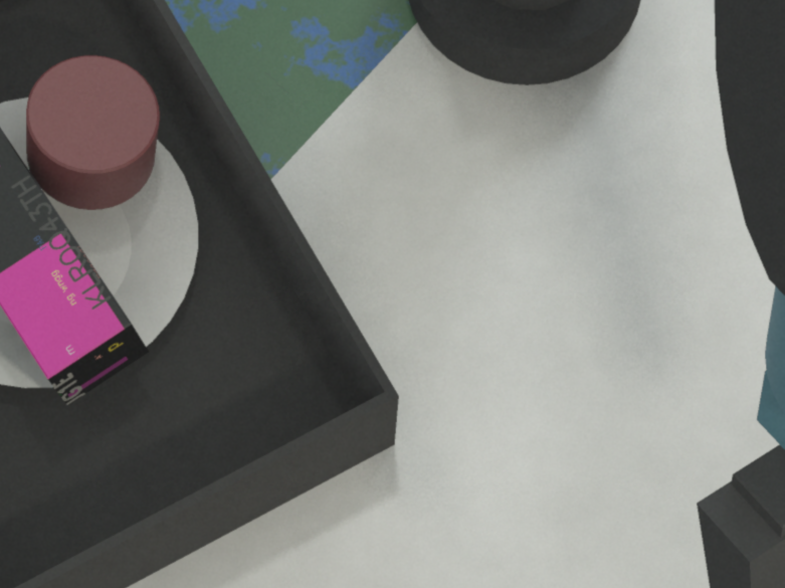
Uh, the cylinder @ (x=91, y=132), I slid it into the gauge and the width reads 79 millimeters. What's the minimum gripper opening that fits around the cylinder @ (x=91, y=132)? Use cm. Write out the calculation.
Real size = 7.9 cm (your figure)
Answer: 7.9 cm
